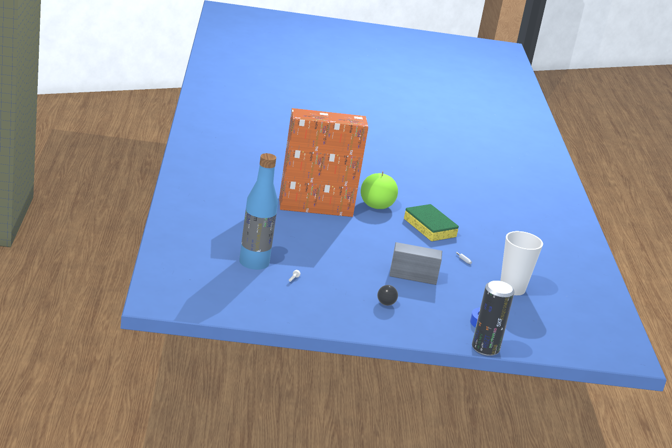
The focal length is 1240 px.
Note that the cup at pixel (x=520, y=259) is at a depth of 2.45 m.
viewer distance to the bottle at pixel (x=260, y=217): 2.38 m
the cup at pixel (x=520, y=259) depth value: 2.45 m
